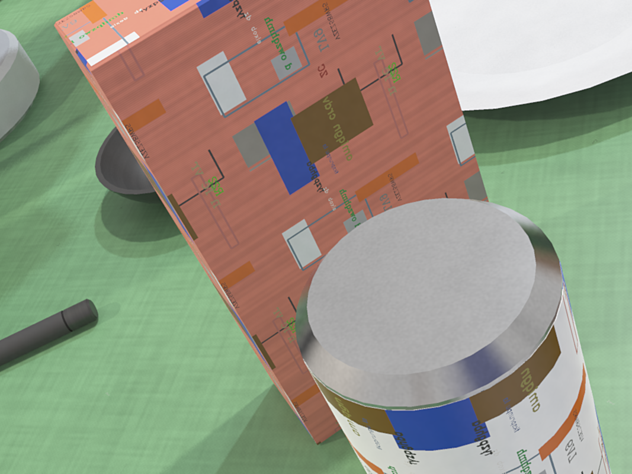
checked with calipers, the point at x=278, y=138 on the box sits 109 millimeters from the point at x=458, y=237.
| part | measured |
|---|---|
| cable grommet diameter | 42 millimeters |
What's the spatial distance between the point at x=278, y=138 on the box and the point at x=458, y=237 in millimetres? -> 109 millimeters.
